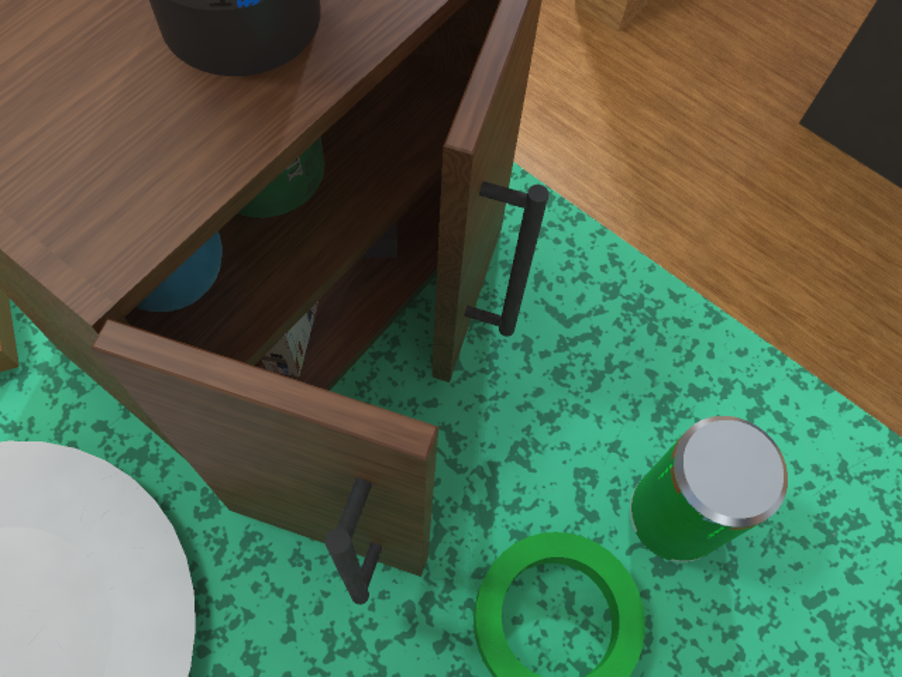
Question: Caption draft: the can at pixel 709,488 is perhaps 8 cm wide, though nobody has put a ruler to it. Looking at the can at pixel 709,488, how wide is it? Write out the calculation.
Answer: Depth: about 49.7 cm
Edges: (667, 451), (746, 530)
Apparent span = sqrt((746 - 667)^2 + (530 - 451)^2) = 112 px
Focal length: about 860 px
Real span = depth * apparent span / focal length = 49.7 * 112 / 860 = 6.5 cm
